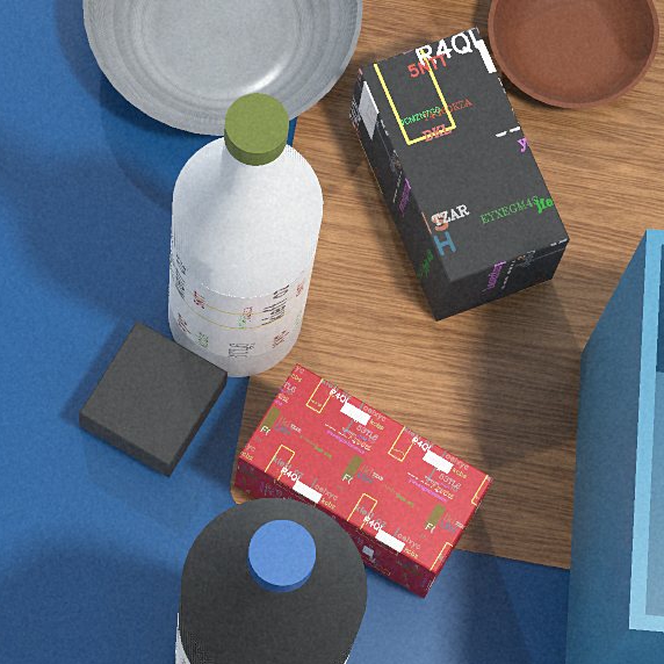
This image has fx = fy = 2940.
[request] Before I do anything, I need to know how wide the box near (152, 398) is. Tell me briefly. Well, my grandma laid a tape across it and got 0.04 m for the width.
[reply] For the box near (152, 398), the width is 0.04 m.
